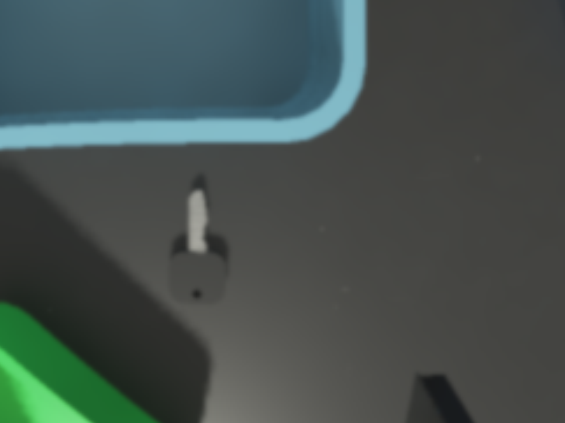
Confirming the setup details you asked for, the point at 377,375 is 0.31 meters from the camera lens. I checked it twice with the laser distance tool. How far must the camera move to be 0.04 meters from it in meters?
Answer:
0.27 meters
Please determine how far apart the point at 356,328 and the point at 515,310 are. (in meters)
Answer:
~0.108 meters
